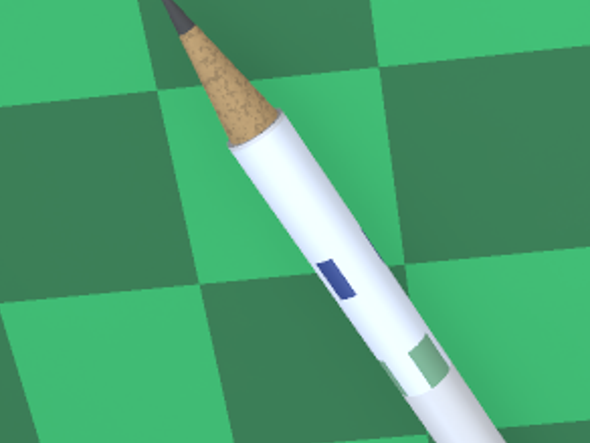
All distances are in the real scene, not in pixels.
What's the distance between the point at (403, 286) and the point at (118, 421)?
Roughly 2.3 in.
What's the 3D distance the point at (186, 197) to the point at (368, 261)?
Roughly 1.2 in.
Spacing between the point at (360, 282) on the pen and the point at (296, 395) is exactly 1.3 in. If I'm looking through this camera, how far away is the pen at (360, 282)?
Roughly 8.2 in.
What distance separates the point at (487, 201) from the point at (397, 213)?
Roughly 0.6 in.
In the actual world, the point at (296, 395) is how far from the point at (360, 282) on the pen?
1.3 in.
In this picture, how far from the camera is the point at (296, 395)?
Roughly 9.1 in.
